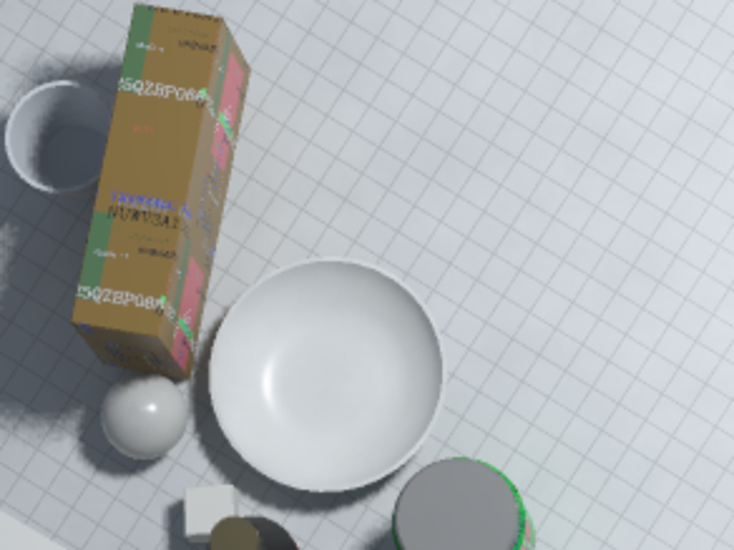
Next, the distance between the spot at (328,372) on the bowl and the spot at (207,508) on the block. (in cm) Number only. 12
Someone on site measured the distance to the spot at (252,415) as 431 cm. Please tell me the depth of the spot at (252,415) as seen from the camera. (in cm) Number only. 431
